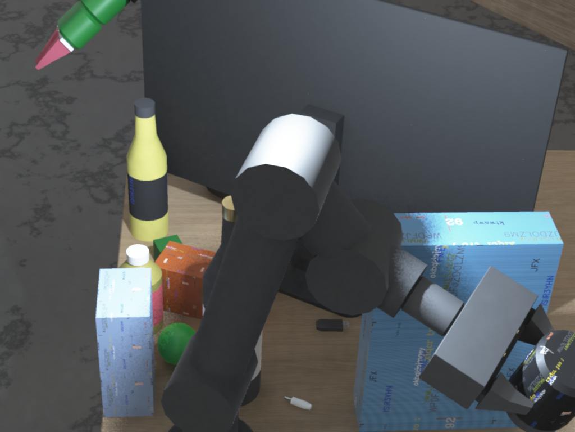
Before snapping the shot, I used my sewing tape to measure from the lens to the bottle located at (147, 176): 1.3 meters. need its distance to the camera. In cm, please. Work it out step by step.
Depth ≈ 130.0 cm (your figure)
There's nothing to calculate: the depth is 130.0 cm.
